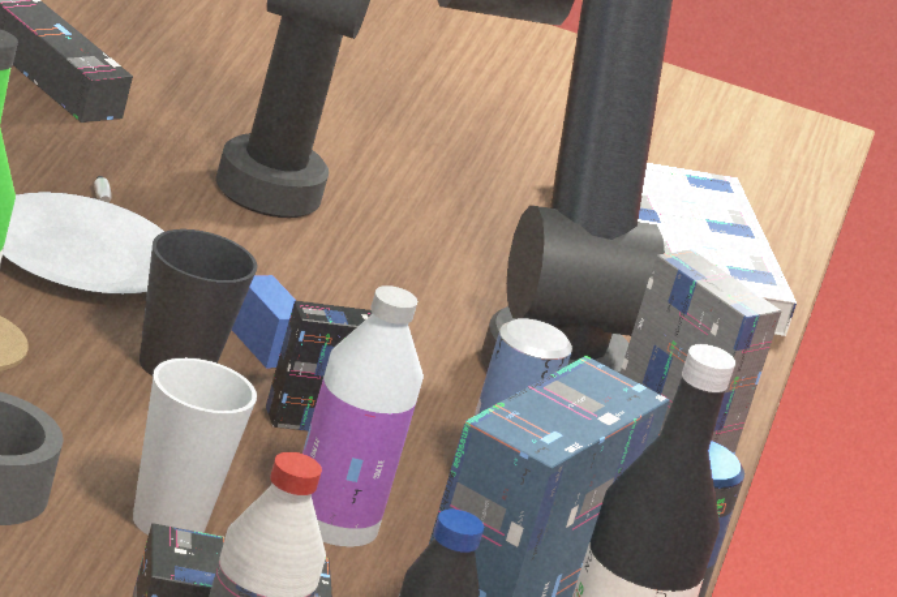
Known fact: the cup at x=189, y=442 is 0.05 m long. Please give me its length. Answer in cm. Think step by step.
True span ~ 5.0 cm (from the question)
So the length is 5.0 cm.
